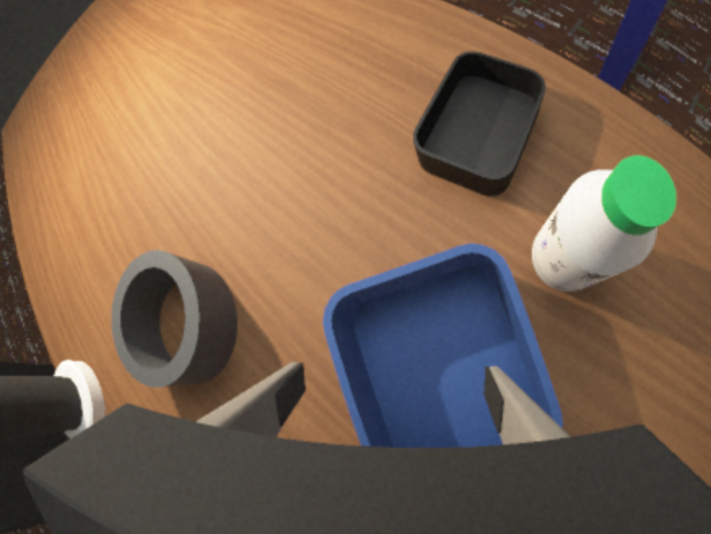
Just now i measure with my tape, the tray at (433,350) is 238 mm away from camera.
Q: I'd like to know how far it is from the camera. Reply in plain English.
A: Depth: 238 mm.
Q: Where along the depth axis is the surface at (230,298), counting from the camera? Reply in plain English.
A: That's 285 mm.
